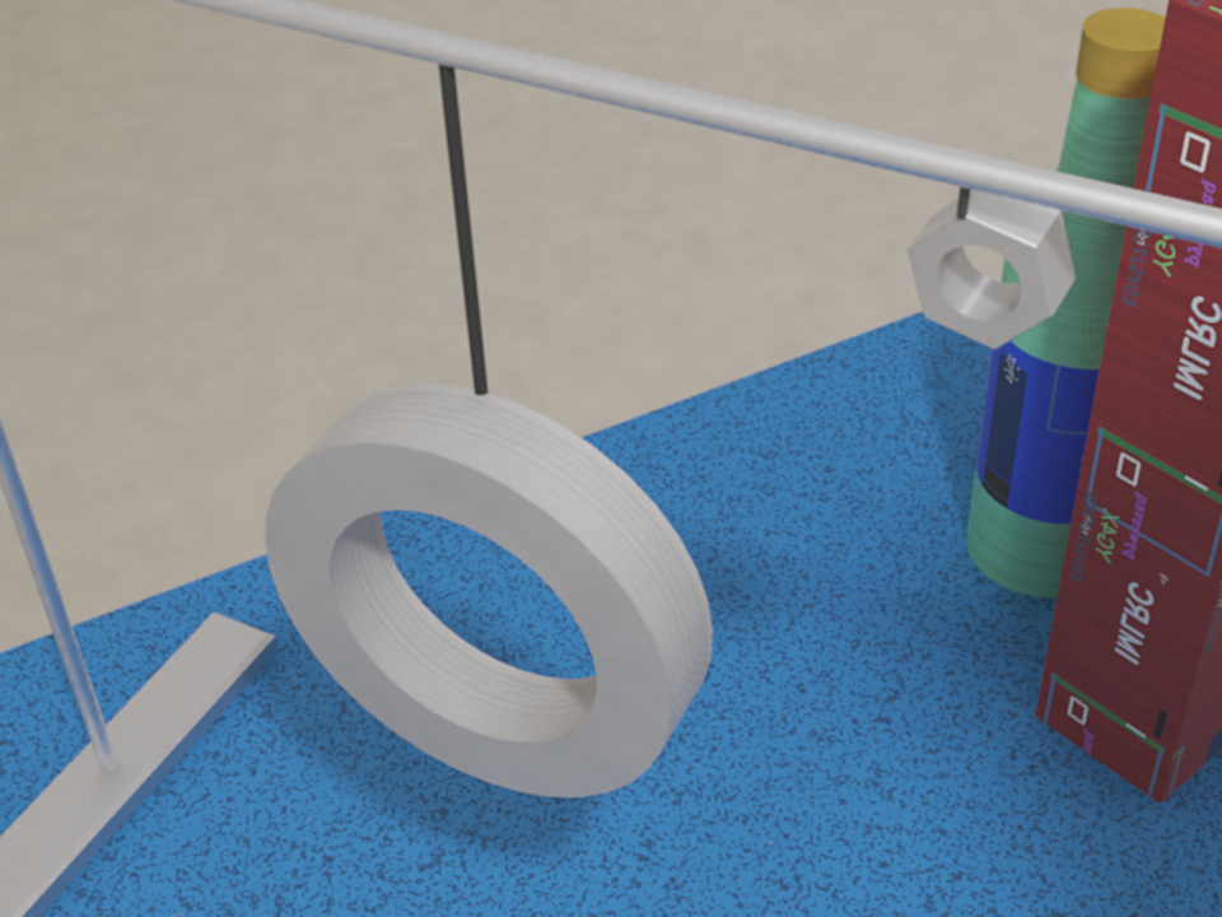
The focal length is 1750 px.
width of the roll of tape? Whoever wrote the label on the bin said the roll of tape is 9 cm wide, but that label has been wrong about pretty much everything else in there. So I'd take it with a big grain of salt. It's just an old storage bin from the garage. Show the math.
Distance: about 41.9 cm
Endpoints: (299, 459), (683, 715)
Apparent span = sqrt((683 - 299)^2 + (715 - 459)^2) = 462 px
Physical span = distance * apparent span / focal length = 41.9 * 462 / 1750 = 11.1 cm
